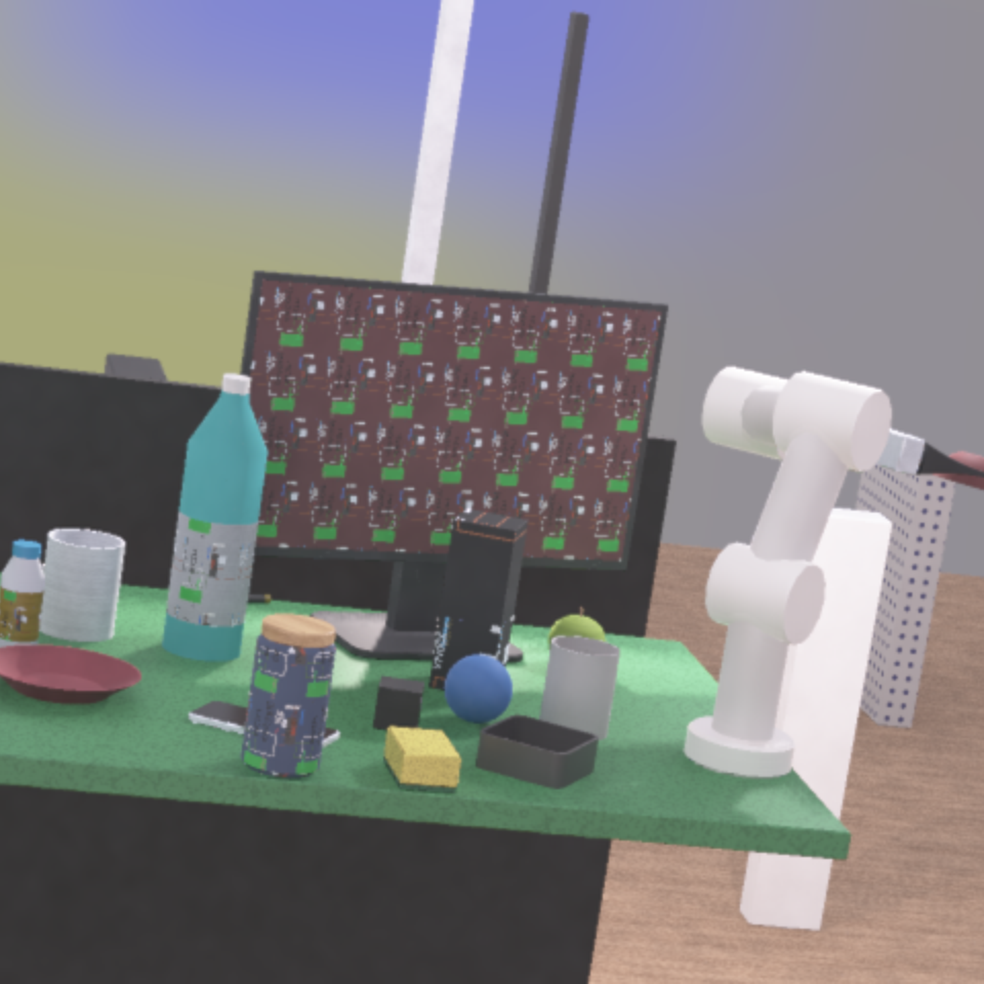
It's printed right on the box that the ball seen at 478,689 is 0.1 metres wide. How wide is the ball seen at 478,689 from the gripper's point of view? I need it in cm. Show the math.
True span = 10.0 cm (as stated)
So the width is 10.0 cm.
